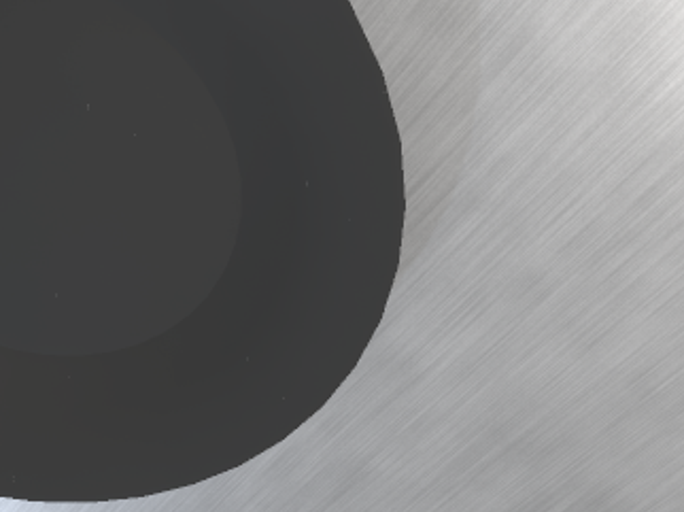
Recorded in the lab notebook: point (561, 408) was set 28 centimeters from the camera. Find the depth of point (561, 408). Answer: 28 centimeters
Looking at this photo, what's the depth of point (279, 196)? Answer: about 22.4 centimeters
